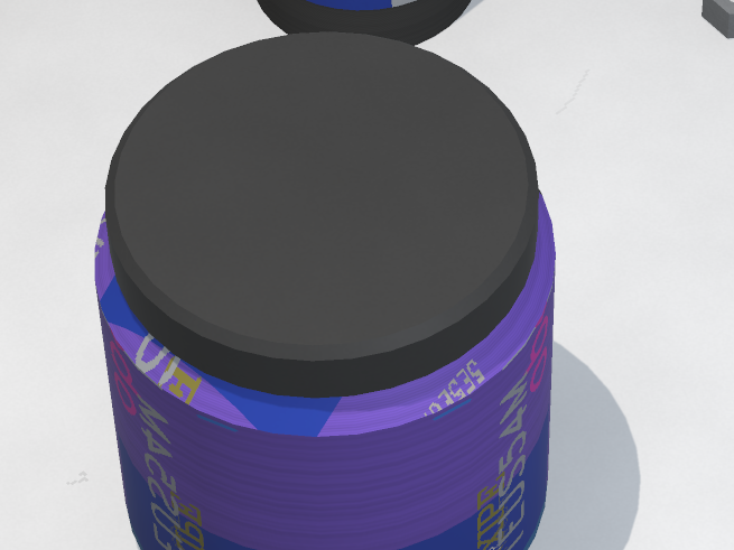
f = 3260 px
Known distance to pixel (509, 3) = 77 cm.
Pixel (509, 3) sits 77 cm from the camera.
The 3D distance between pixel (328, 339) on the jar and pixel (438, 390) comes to 3 cm.
